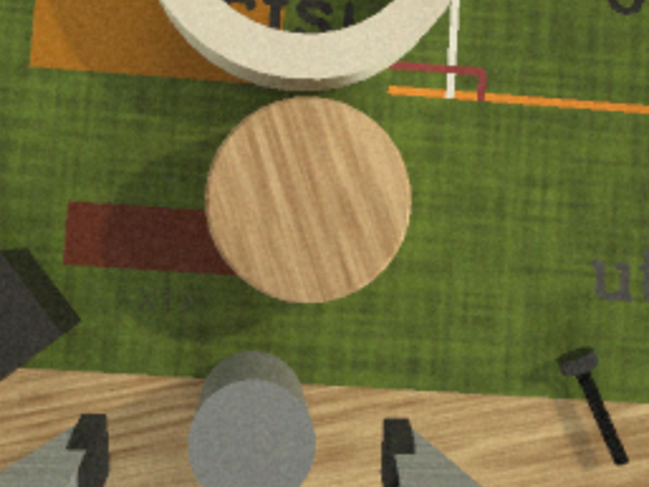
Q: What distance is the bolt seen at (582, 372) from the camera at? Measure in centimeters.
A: 27.2 centimetres.
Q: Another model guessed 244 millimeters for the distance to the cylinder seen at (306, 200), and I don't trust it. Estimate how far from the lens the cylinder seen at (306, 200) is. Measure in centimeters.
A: 24.8 centimetres.
